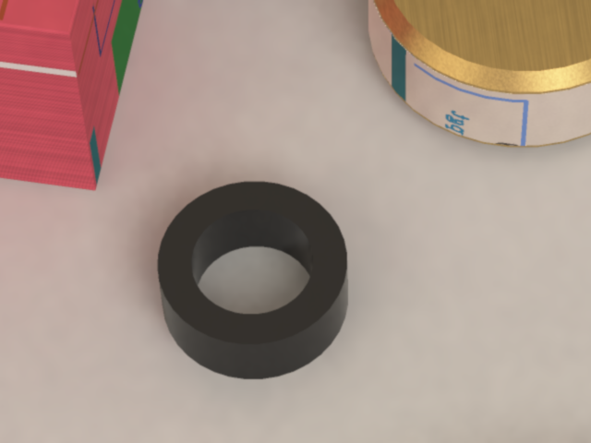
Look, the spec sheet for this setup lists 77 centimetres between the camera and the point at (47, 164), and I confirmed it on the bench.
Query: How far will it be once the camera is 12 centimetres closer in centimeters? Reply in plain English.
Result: Going by the figure you gave, it's 65 centimetres.
